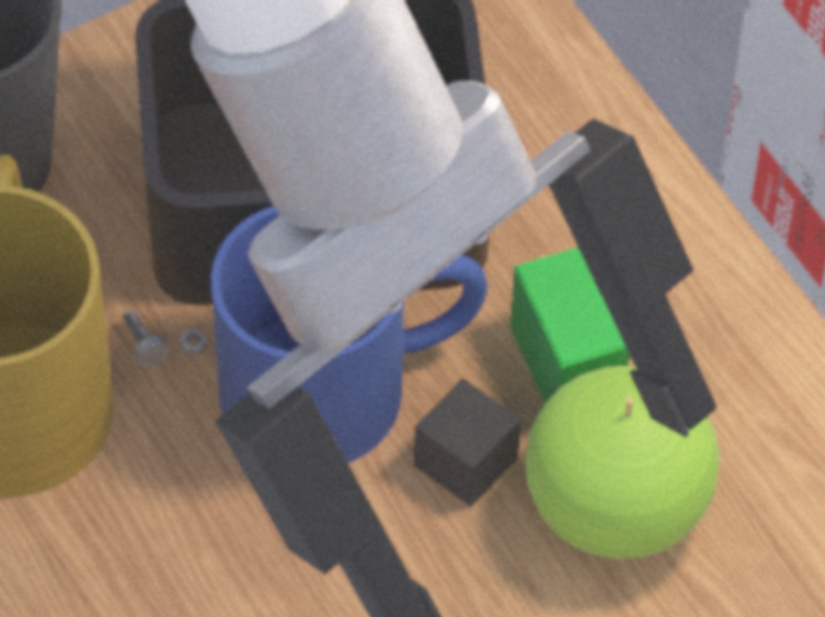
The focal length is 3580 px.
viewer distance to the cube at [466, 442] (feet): 4.6
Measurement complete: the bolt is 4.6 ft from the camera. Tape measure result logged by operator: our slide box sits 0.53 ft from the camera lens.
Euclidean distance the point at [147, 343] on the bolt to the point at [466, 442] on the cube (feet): 0.4
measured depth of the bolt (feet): 4.6
